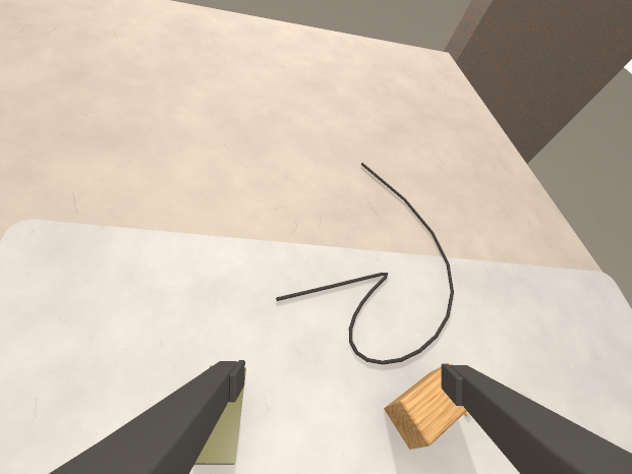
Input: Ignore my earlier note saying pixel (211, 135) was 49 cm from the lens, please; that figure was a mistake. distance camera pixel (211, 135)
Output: 43 cm
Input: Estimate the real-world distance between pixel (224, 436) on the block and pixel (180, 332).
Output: 9 cm
